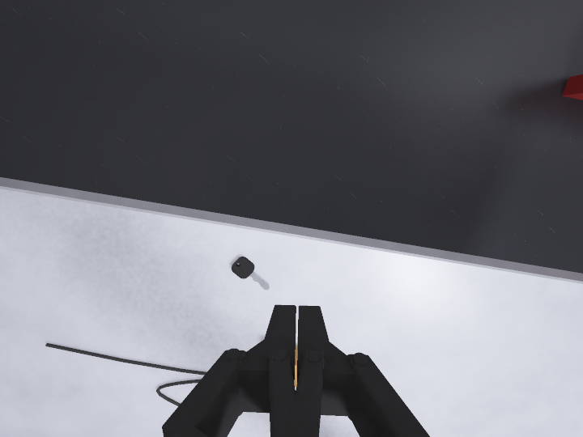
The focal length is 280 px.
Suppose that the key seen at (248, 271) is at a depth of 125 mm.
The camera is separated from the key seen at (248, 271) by 125 mm.
